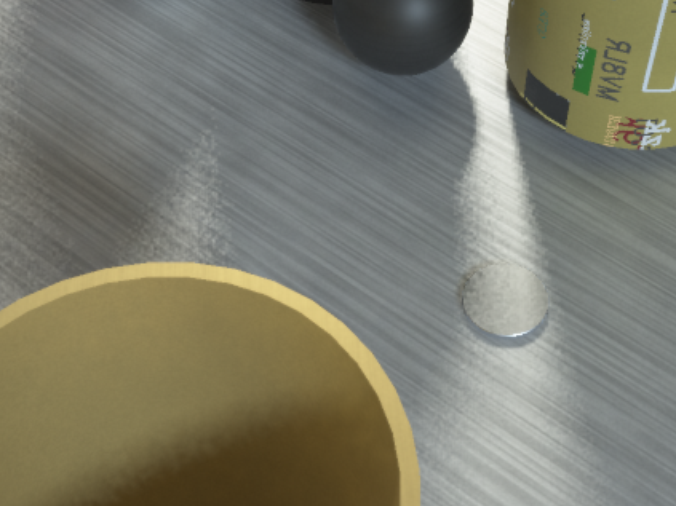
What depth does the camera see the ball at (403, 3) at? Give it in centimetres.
Around 31.9 centimetres
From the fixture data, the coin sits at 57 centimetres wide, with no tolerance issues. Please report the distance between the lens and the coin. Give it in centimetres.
Around 30.2 centimetres
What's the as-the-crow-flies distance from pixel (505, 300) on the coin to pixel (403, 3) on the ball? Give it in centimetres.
Around 8.4 centimetres
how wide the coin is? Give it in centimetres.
It looks closer to 2.2 centimetres, so I'd double-check that 57 centimetres.
